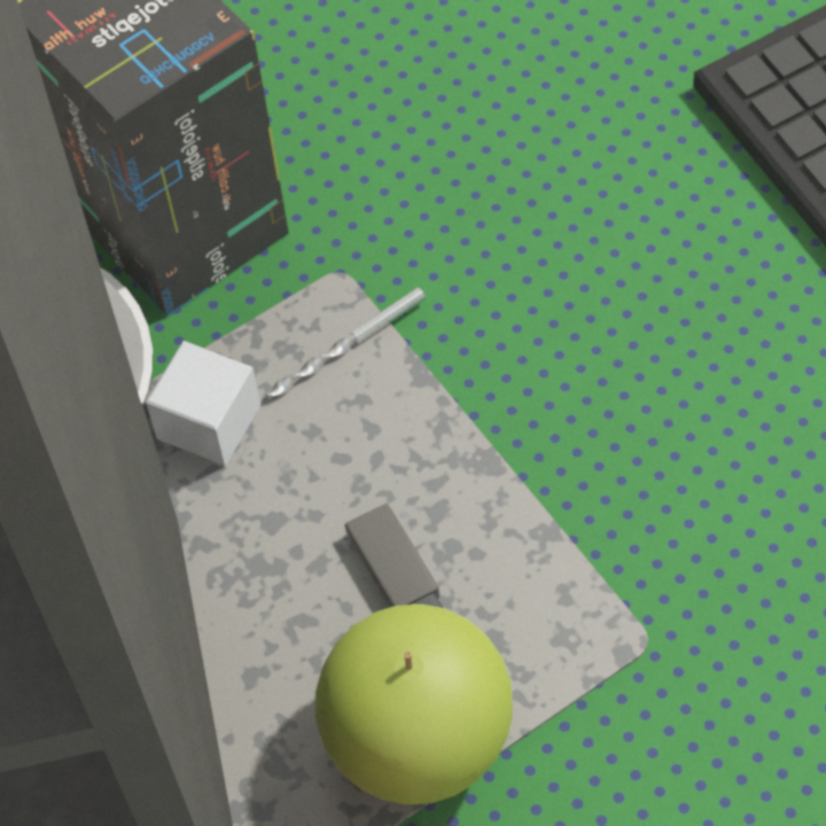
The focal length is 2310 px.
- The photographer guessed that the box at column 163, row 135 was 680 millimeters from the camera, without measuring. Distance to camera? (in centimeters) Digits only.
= 85.2
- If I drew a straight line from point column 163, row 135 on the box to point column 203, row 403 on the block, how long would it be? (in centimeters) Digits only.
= 10.3
